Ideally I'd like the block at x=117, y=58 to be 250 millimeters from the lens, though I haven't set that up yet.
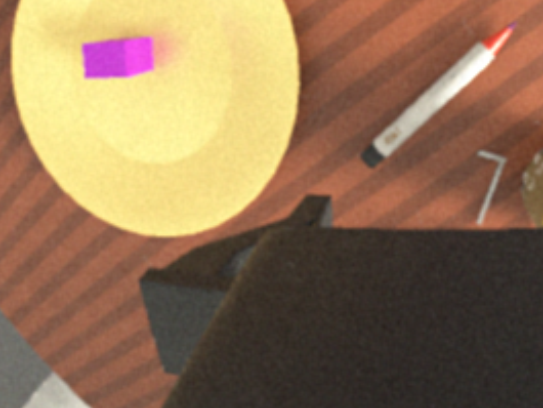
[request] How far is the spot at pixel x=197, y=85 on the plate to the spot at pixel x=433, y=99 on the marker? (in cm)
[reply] Roughly 17.6 cm.
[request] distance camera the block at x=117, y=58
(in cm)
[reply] Roughly 34.3 cm.
